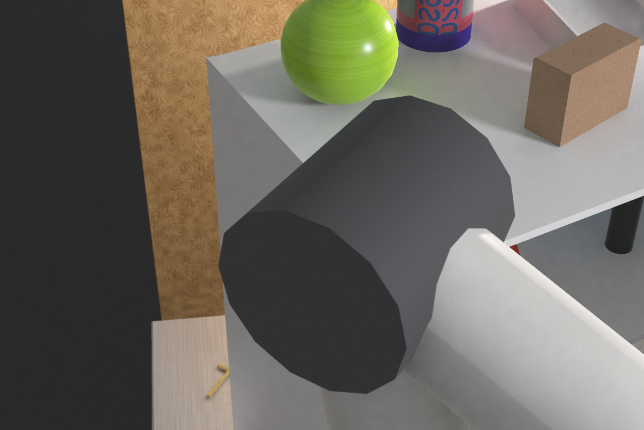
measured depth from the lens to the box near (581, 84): 71.7 cm
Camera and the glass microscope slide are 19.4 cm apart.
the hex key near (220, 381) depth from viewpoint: 116.5 cm
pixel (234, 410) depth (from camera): 106.8 cm
